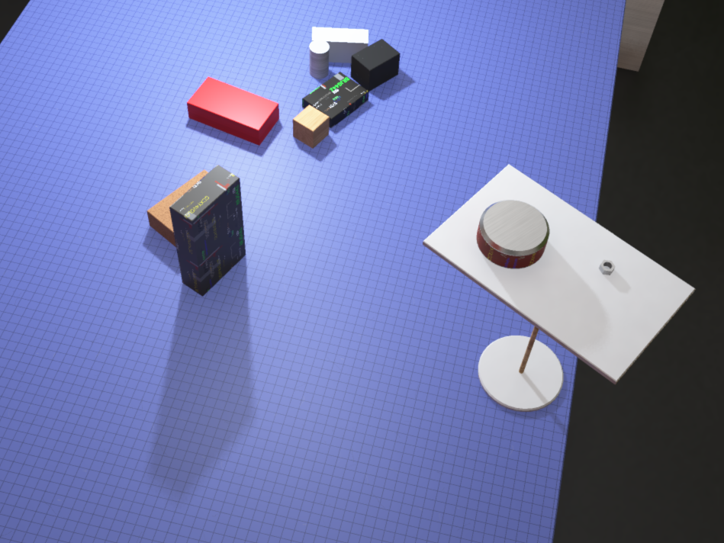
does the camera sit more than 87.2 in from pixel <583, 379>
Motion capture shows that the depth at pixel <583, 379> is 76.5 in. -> No.
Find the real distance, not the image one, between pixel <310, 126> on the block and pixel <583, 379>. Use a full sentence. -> Between pixel <310, 126> on the block and pixel <583, 379>, the distance is 34.7 in.
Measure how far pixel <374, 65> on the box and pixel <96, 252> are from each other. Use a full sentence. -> Taking depth into account, pixel <374, 65> on the box and pixel <96, 252> are 18.2 in apart.
